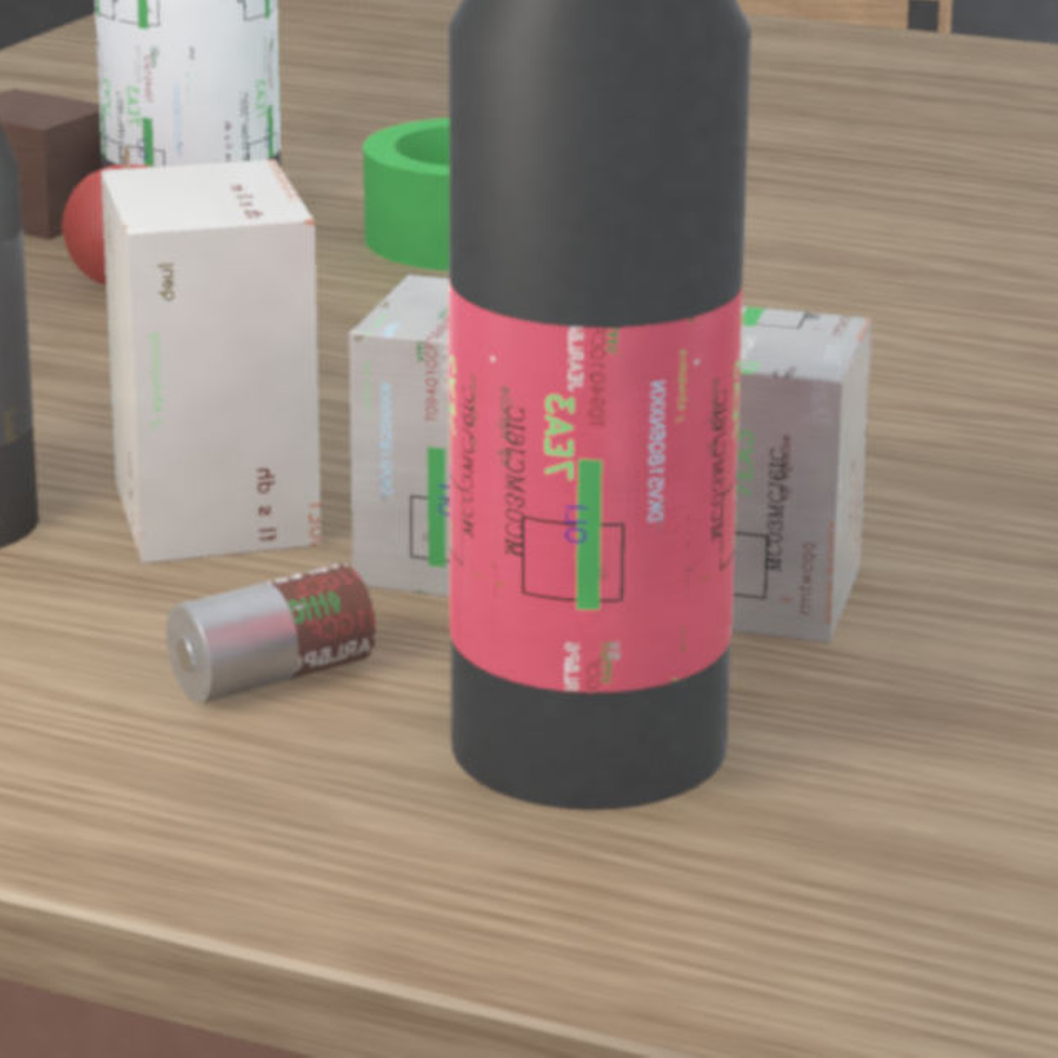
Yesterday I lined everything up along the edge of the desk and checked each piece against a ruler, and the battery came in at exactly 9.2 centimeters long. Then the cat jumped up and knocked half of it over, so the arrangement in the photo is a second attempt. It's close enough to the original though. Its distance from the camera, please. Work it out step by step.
True span: about 9.2 cm, as given
Endpoints: (170, 658), (372, 608)
Span in the image = sqrt((372 - 170)^2 + (658 - 608)^2) = 208 px
Focal length: about 2760 px
Depth = focal length * true span / span in the image = 2760 * 9.2 / 208 = 122.1 cm
